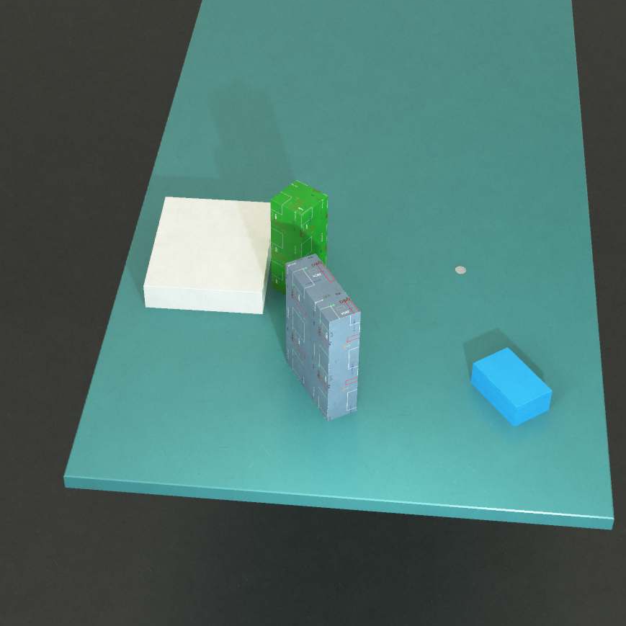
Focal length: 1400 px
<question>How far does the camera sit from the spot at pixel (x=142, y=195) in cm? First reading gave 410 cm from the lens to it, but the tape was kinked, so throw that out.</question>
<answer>422</answer>
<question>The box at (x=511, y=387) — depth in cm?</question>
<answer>231</answer>
